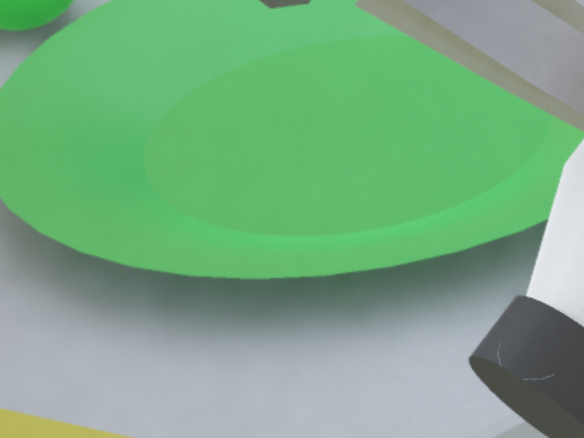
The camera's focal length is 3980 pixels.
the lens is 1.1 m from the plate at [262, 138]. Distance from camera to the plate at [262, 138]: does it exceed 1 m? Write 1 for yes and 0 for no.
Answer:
1
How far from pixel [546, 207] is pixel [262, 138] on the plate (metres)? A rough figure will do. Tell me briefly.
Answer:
Straight line: 0.11 m.
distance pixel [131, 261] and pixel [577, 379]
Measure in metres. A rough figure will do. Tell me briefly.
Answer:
I get 0.34 m.
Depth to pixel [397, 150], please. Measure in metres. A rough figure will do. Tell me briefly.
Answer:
Depth: 1.08 m.
